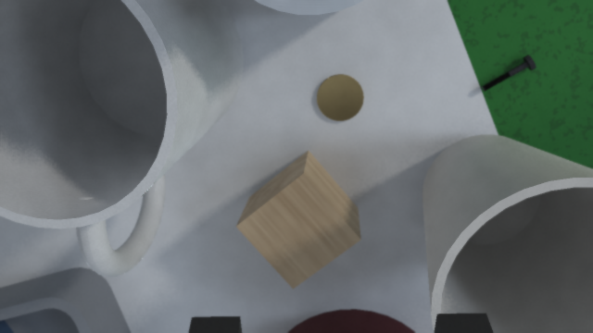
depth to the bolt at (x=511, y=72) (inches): 10
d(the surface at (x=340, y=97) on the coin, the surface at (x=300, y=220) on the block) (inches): 2.5
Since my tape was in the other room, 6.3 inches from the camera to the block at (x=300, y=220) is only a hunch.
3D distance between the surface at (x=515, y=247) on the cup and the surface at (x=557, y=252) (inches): 1
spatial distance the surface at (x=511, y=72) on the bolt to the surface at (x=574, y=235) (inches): 3
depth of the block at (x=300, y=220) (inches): 9.6
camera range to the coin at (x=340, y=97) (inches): 10.5
